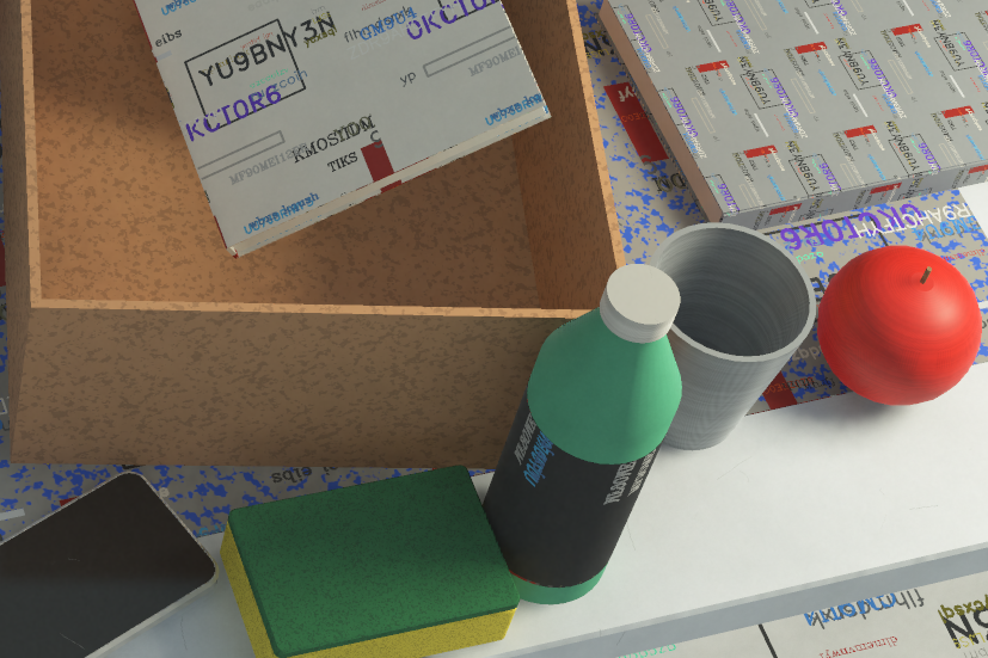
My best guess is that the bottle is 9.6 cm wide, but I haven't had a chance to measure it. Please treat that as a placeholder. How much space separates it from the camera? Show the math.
Physical size ≈ 6.0 cm
Edge pixels: (518, 406), (654, 458)
Size in pixels = √((654 − 518)² + (458 − 406)²) = 146 px
Focal length ≈ 2890 px
Distance from the camera = focal length × physical size ÷ size in pixels = 2890 × 6.0 ÷ 146 = 118.8 cm
